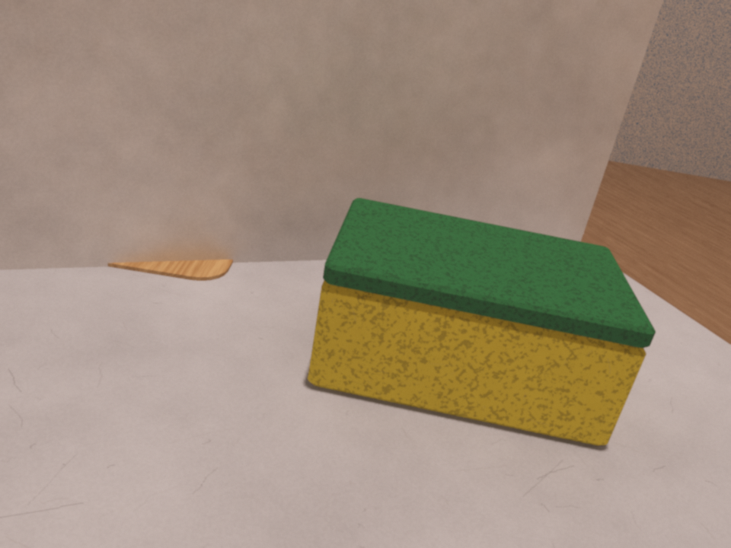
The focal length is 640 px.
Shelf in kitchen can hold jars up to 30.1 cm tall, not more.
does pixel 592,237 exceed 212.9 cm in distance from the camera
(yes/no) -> yes
